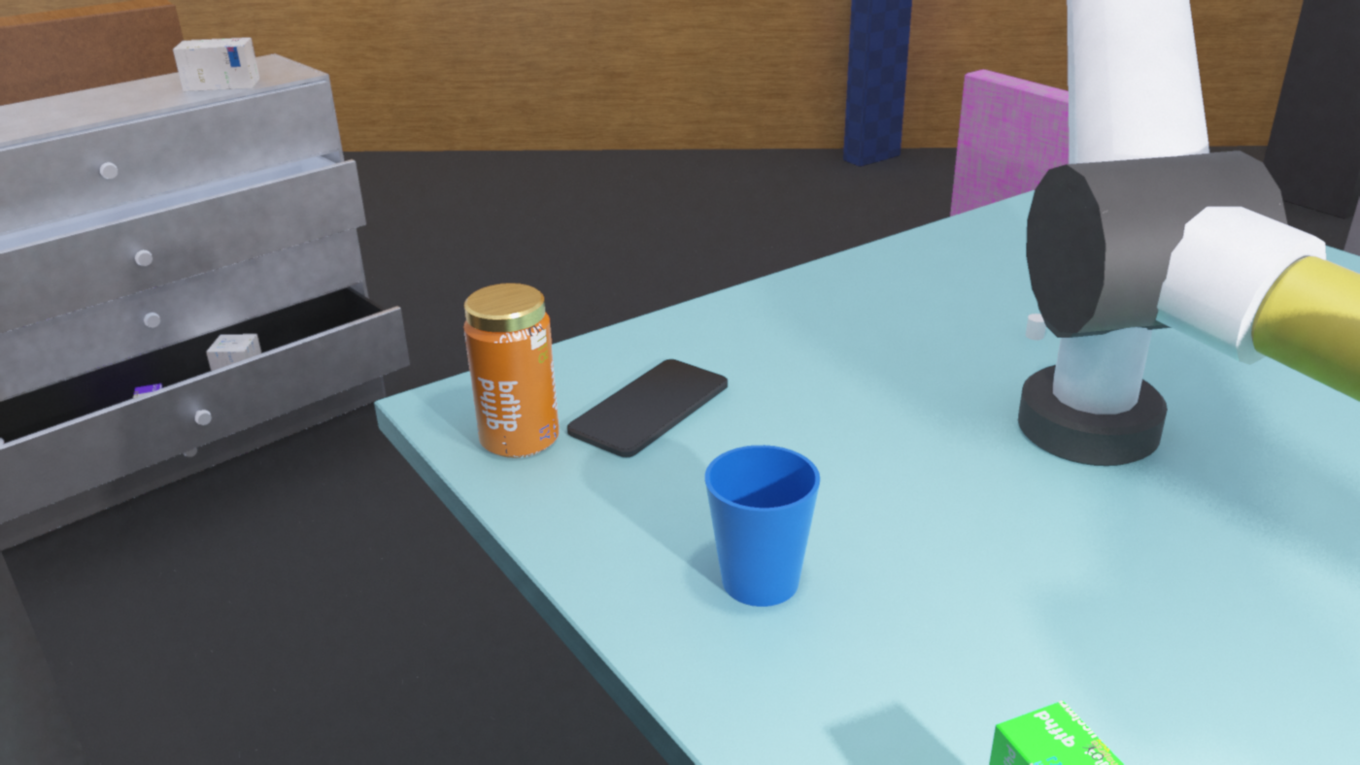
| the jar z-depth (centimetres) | 83.5 |
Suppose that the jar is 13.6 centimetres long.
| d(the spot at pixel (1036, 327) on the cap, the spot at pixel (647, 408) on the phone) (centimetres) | 37.5 |
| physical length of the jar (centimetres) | 13.6 |
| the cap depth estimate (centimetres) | 102.8 |
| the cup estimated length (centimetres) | 10.3 |
